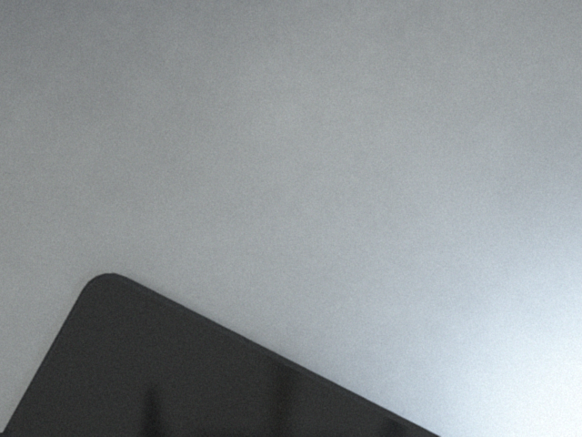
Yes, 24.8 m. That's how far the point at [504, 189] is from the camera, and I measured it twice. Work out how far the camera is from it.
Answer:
Roughly 24.8 cm. The 24.8 m figure must have the wrong number or unit.
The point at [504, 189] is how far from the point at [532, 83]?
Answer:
4.2 cm
